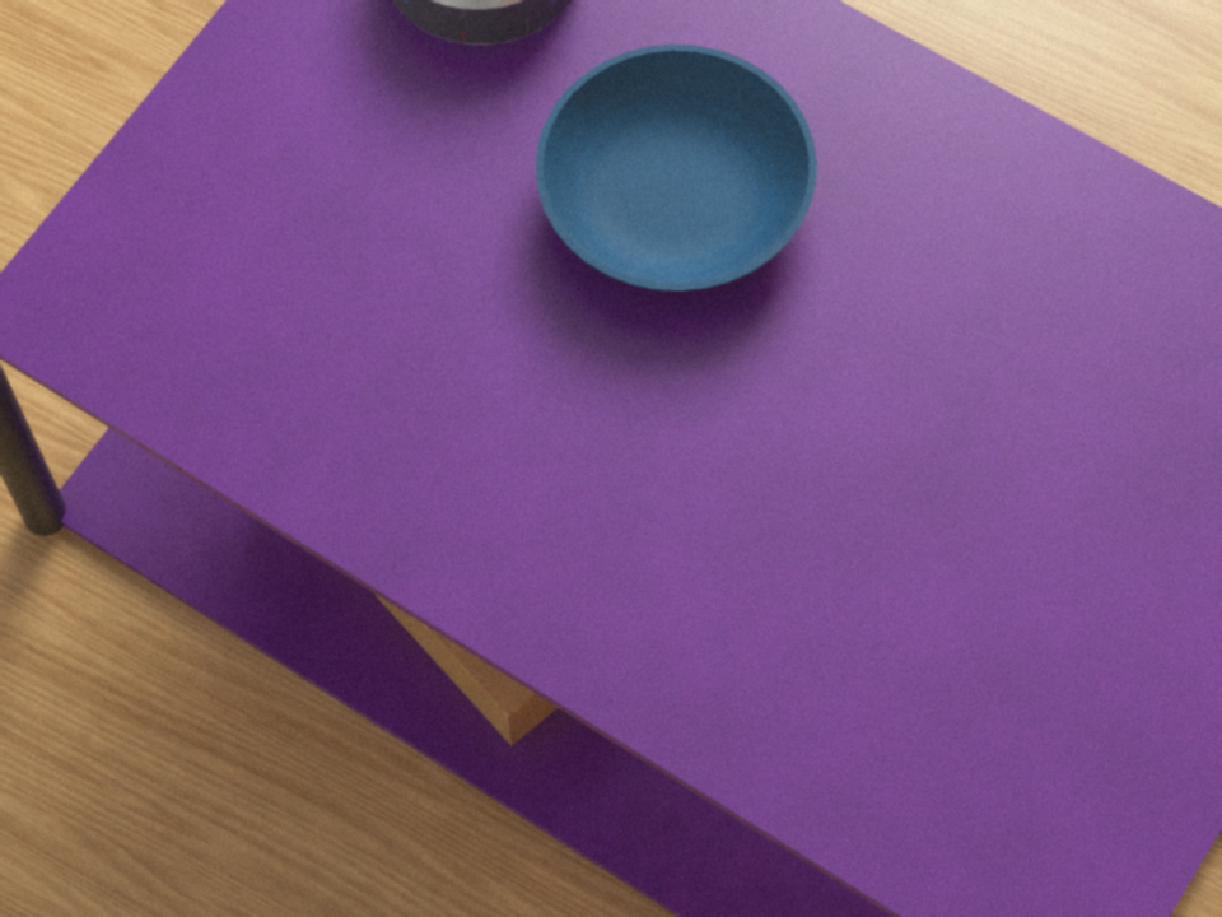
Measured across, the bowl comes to 109 mm.
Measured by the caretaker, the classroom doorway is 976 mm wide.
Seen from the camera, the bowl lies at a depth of 1180 mm.
